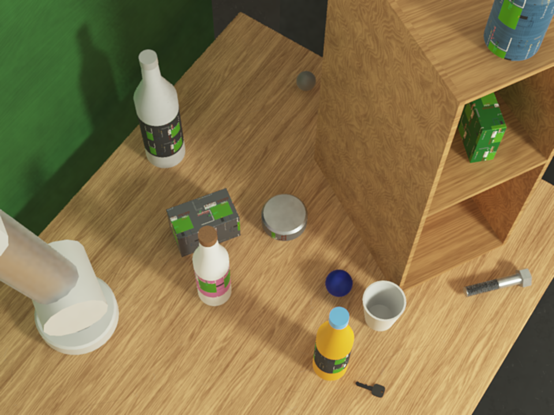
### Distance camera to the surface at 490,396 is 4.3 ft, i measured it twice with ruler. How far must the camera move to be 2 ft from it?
2.3 ft

